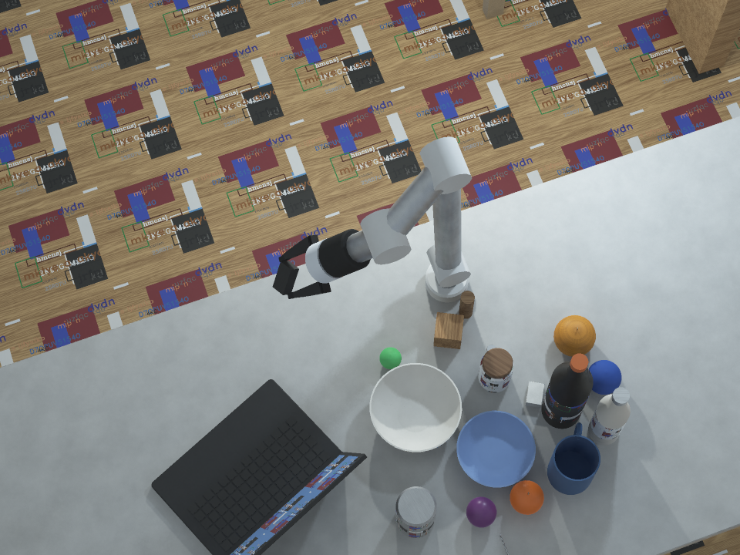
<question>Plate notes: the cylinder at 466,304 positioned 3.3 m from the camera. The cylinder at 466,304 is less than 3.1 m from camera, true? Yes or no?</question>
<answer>No</answer>
